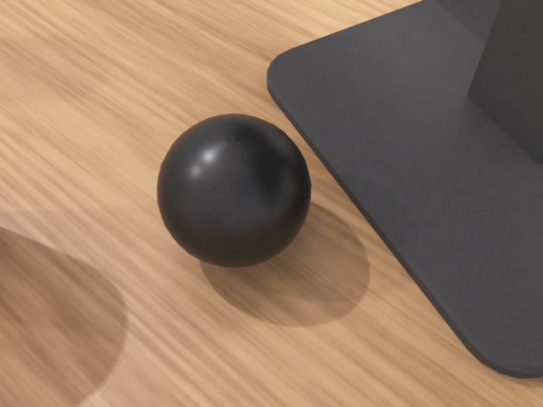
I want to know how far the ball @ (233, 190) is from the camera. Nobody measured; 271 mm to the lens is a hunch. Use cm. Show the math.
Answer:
True size ≈ 6.3 cm
Edge pixels: (161, 215), (307, 166)
Size in pixels = sqrt((307 - 161)^2 + (215 - 166)^2) = 154 px
Focal length ≈ 590 px
Distance = focal length * true size / size in pixels = 590 * 6.3 / 154 = 24.1 cm
